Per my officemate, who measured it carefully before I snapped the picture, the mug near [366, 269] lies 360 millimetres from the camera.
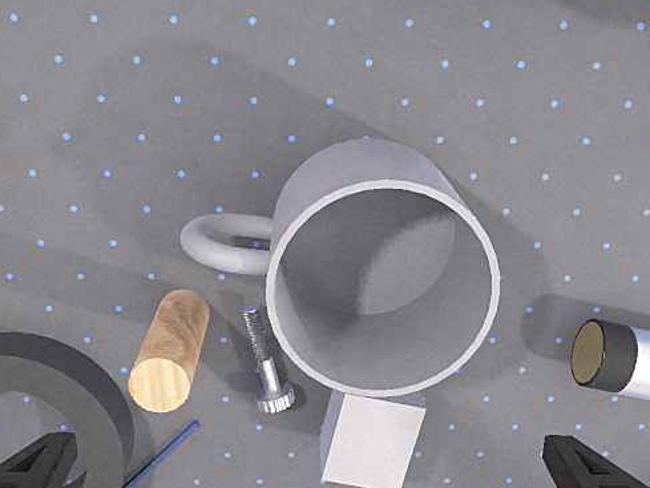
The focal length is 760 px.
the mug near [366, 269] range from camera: 360 millimetres
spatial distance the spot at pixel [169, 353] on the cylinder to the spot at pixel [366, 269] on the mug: 105 millimetres
